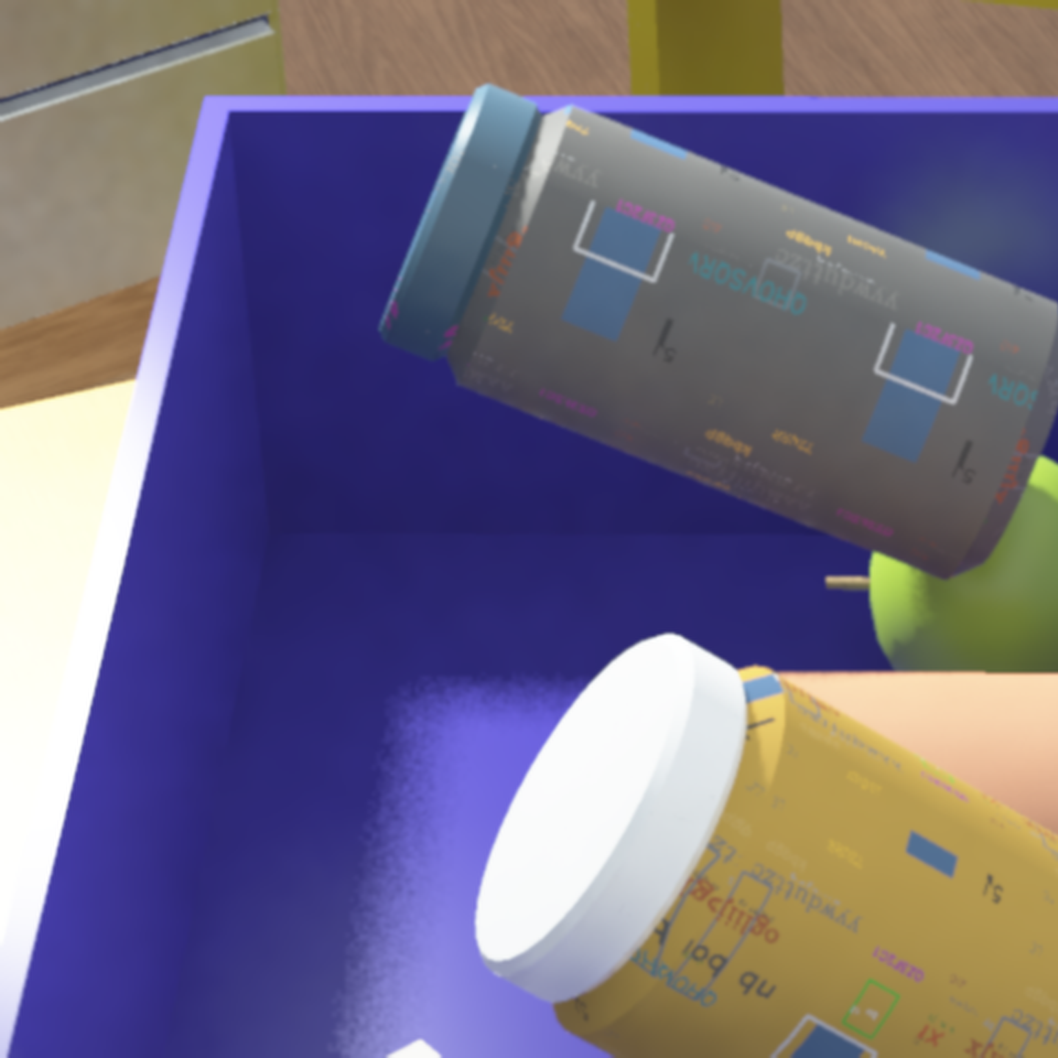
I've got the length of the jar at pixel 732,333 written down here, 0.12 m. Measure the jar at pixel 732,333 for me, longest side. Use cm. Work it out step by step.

Physical span ≈ 12.0 cm, as given
So the length is 12.0 cm.
